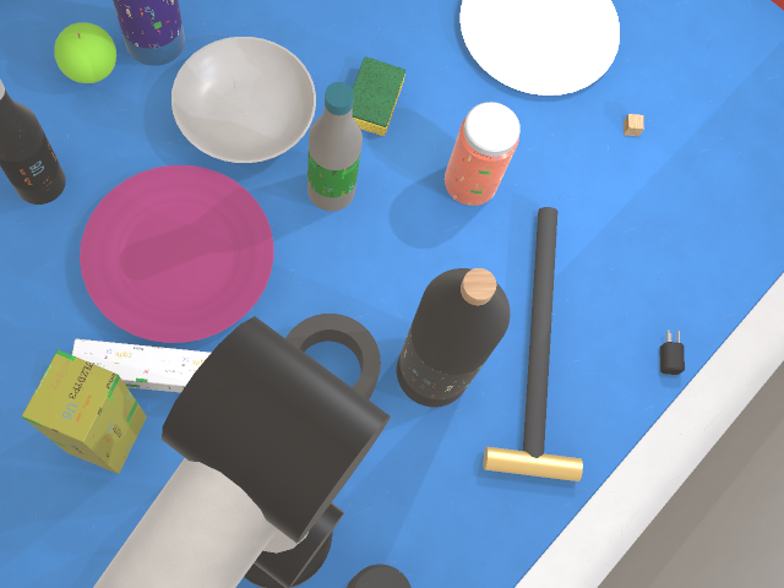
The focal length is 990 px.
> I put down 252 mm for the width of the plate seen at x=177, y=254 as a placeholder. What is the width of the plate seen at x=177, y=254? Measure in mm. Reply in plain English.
Looks like 225 mm.
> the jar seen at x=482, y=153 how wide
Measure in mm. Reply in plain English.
Roughly 65 mm.
